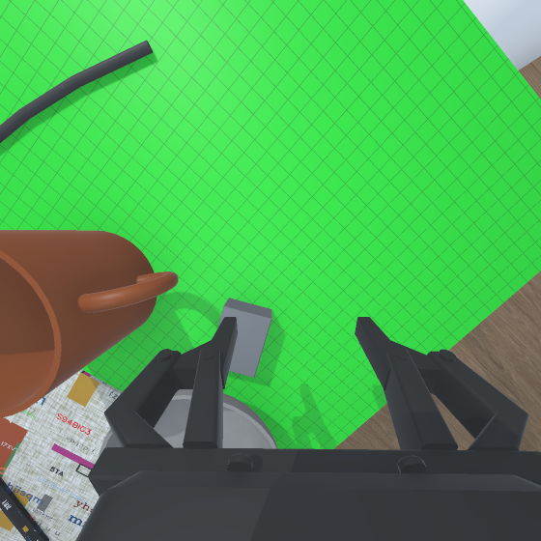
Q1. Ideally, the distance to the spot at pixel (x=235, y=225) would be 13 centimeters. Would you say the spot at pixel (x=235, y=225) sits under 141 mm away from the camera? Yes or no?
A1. No.

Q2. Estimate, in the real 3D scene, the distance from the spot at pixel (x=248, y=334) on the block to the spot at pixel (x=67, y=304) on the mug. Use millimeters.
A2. Somewhere around 107 mm.

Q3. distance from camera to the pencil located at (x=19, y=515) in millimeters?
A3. The camera is 217 mm from the pencil located at (x=19, y=515).

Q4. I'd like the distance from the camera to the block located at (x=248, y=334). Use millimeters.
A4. Depth: 168 mm.

